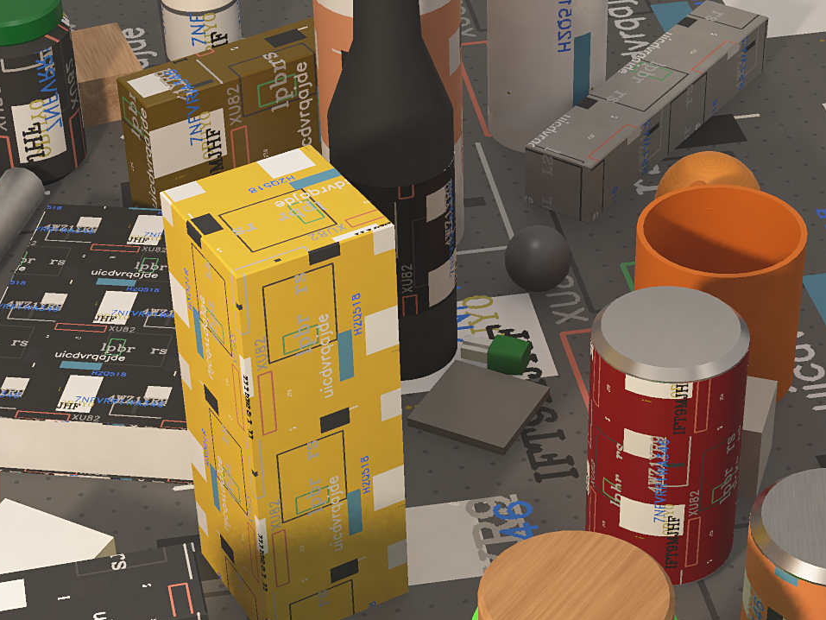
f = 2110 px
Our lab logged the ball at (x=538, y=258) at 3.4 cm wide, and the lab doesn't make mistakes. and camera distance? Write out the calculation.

Physical size = 3.4 cm (your figure)
Edges: (505, 258), (570, 258)
Size in pixels = 570 − 505 = 65 px
Depth = focal length × physical size ÷ size in pixels = 2110 × 3.4 ÷ 65 = 110.4 cm
